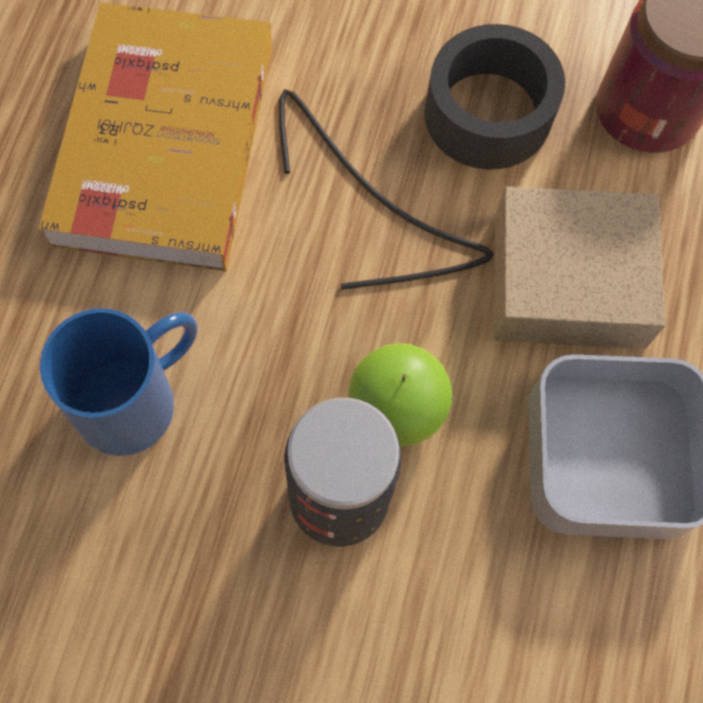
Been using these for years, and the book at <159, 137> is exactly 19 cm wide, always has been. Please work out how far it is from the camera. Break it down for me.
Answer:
Actual size = 19.0 cm, as given
Edges: (69, 116), (250, 152)
Size in the image = √((250 - 69)² + (152 - 116)²) = 185 px
Focal length ≈ 1050 px
Distance from the camera = focal length × actual size / size in the image = 1050 × 19.0 / 185 = 107.8 cm
